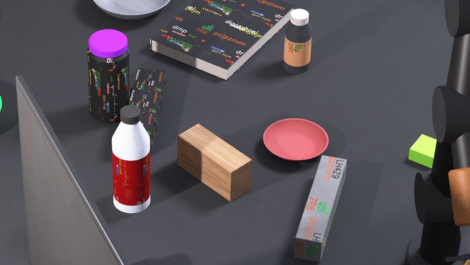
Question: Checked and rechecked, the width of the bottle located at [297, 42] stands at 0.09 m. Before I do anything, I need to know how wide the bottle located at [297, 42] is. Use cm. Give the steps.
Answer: True size = 9.0 cm (from the question)
No estimate is needed, so the answer is 9.0 cm.
